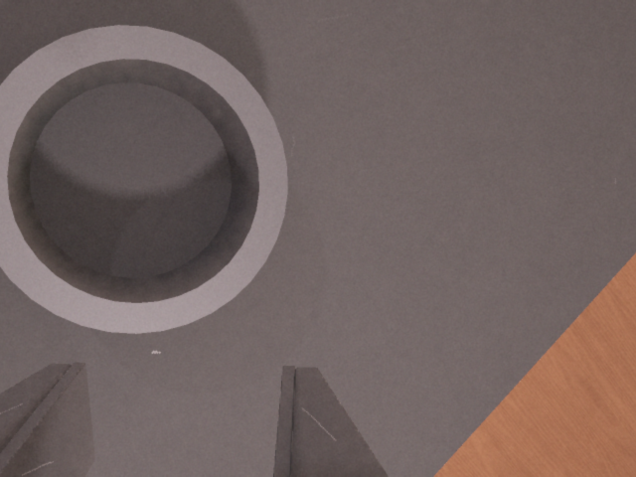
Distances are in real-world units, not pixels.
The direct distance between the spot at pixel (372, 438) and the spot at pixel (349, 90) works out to 0.159 m.
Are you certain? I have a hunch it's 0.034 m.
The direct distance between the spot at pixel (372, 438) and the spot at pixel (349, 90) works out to 0.159 m.
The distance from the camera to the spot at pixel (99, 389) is 0.227 m.
